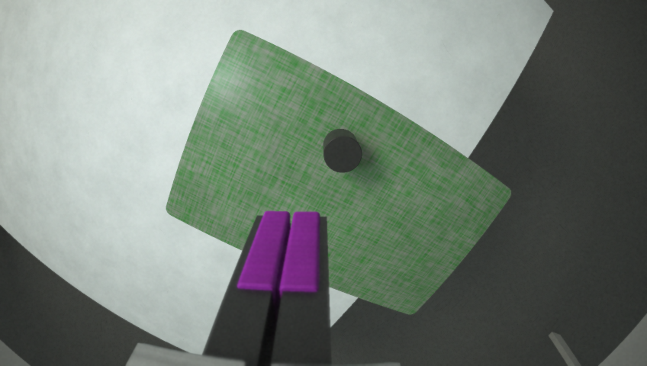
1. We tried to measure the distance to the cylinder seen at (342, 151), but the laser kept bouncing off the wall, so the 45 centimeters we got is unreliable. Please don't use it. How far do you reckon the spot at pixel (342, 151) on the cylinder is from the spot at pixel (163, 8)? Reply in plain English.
About 31.5 centimeters apart.
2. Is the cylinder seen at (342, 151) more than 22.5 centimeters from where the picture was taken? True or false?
true
